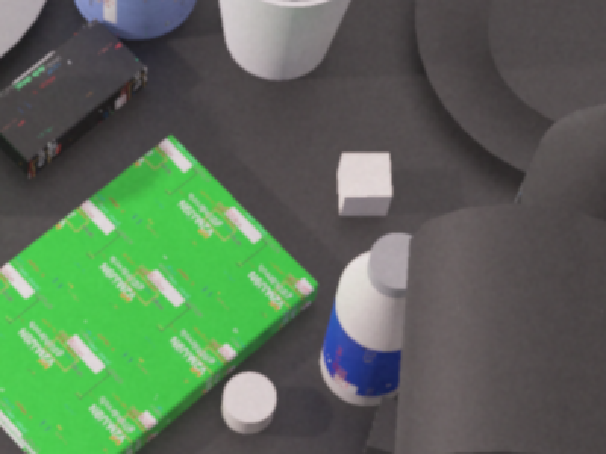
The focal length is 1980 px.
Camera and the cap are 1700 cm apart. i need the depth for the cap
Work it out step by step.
1700 cm can't be right, so I'll go by the picture.
Real span ~ 2.8 cm
Opposite edges: (223, 403), (274, 403)
Span in the image = 274 - 223 = 51 px
Distance from the camera = focal length * real span / span in the image = 1980 * 2.8 / 51 = 108.7 cm
